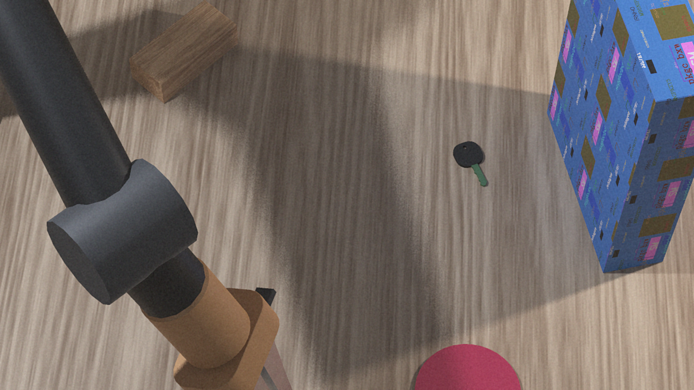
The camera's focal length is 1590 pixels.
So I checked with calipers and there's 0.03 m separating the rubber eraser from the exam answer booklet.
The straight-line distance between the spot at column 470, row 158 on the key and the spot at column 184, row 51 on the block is 0.31 m.
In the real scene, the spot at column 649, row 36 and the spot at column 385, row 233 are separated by 0.35 m, point to point.
